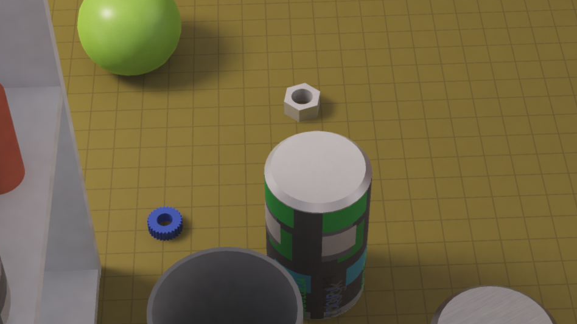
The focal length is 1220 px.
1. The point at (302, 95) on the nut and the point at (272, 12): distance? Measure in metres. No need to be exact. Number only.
0.11
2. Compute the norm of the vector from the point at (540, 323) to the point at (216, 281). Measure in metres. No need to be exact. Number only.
0.19
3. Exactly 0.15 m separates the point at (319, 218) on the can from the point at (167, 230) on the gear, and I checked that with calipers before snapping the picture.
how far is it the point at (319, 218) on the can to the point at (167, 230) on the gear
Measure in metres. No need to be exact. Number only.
0.15
